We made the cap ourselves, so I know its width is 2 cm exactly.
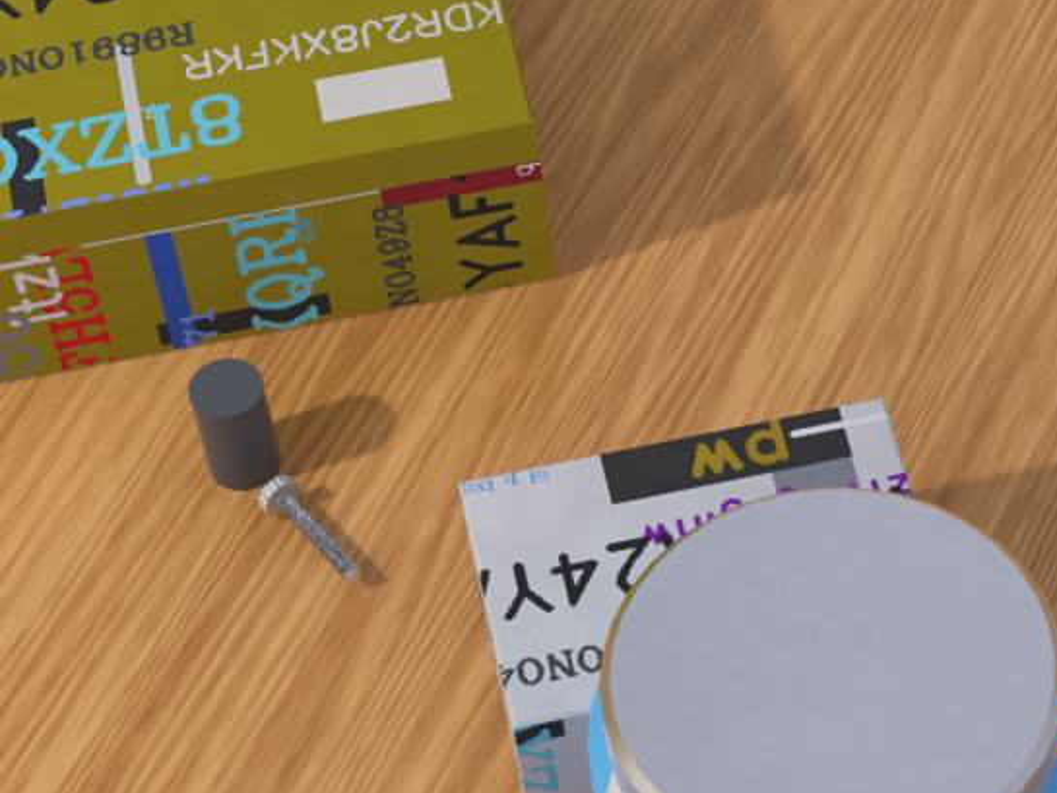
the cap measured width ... 2 cm.
